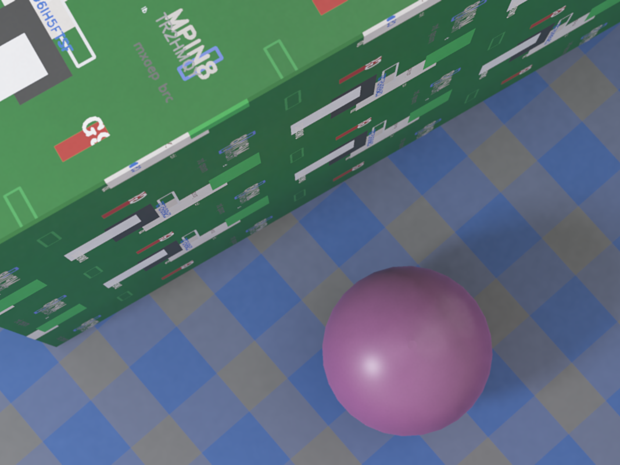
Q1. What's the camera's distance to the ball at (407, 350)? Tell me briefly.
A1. It's about 17.7 inches away.

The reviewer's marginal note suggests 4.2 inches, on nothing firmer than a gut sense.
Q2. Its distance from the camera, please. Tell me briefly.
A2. Approximately 17.7 inches.

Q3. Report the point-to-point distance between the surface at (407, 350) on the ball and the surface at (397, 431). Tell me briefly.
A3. Approximately 1.3 inches.

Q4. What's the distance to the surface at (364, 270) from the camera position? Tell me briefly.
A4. About 20.1 inches from the camera.

